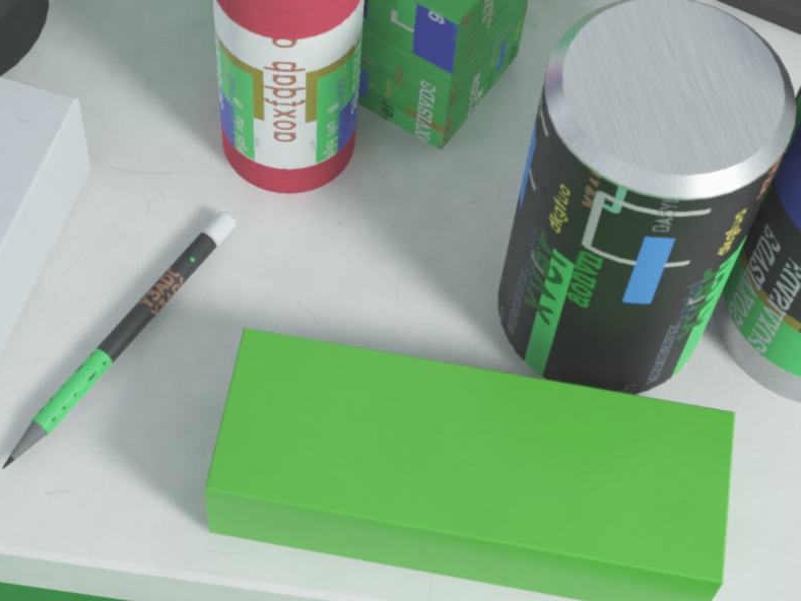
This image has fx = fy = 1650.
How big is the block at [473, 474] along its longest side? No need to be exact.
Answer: 15 cm
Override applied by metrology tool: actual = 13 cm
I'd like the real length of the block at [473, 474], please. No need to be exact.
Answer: 13 cm
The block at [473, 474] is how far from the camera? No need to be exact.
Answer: 42 cm
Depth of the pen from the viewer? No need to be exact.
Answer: 46 cm
